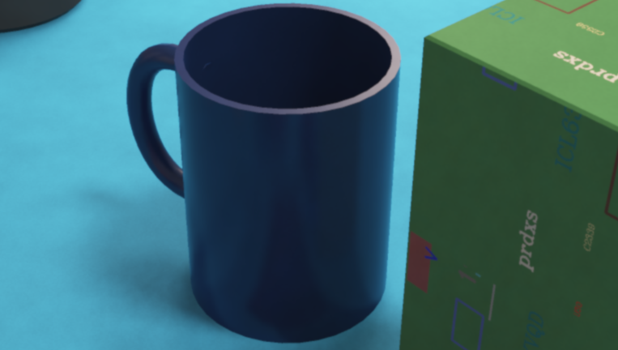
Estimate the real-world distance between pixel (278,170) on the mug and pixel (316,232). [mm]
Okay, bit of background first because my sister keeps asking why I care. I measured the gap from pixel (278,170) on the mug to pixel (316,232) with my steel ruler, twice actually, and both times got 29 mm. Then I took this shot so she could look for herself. Straight line: 29 mm.
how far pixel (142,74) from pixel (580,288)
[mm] Straight line: 197 mm.
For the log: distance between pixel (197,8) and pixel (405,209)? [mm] Straight line: 210 mm.
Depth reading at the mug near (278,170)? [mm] It's 341 mm away.
